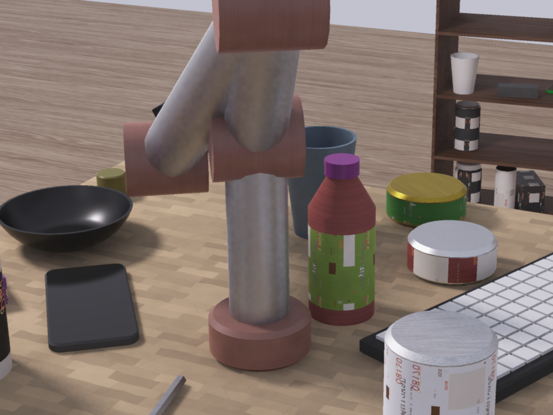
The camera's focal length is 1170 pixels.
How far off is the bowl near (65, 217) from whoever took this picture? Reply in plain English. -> Somewhere near 48.9 in.
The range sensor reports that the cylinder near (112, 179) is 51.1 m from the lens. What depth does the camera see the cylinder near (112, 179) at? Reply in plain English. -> Roughly 51.1 in. The 51.1 m figure must have the wrong number or unit.
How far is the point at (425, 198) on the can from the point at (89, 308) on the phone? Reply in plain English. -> approx 14.6 in
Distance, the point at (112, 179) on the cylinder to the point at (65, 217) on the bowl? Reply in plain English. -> I get 3.2 in.
